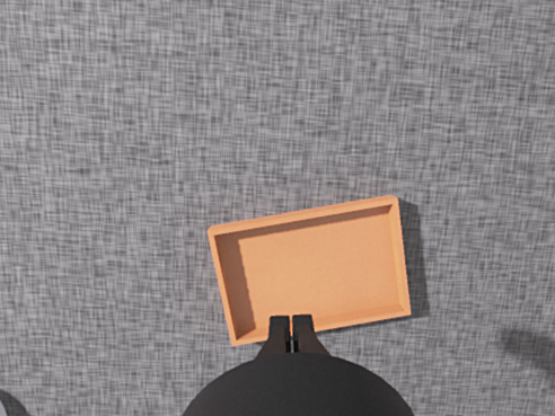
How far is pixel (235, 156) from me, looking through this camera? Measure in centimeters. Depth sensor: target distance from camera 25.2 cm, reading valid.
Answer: 25.2cm
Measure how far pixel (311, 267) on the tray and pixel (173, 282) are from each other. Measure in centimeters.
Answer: around 10.2cm
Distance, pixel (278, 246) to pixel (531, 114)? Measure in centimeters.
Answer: around 20.2cm
